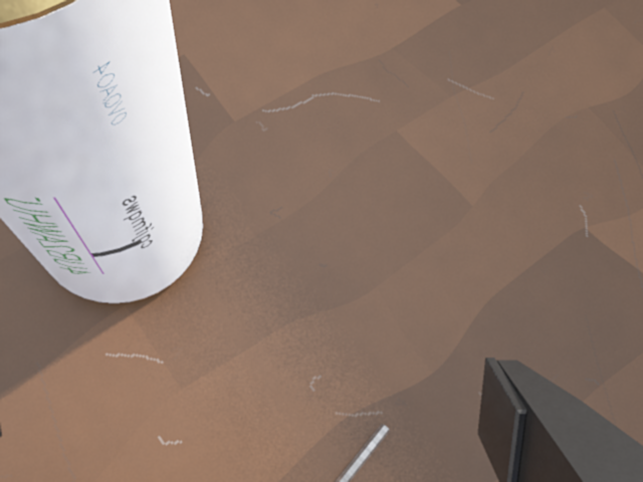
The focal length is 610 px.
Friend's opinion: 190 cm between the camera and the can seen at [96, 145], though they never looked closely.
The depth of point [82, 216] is 13.6 cm.
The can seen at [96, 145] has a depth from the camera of 11.5 cm.
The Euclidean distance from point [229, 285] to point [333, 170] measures 5.8 cm.
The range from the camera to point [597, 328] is 21.6 cm.
